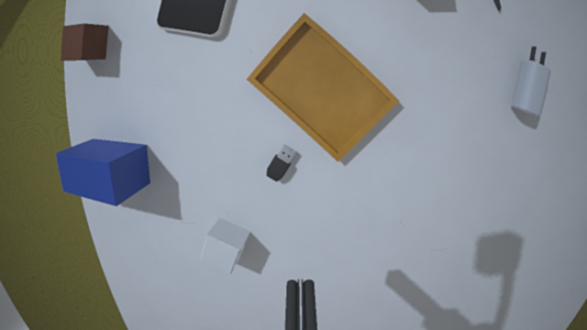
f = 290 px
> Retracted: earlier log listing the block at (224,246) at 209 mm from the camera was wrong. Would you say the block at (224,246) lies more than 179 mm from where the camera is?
Yes.
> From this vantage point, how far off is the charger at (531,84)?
176 mm.
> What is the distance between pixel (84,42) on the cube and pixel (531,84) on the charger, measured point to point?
406 mm.
